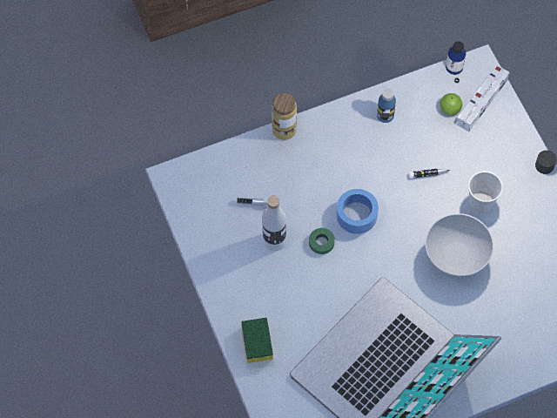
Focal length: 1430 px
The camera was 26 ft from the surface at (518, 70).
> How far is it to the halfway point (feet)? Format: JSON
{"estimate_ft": 13}
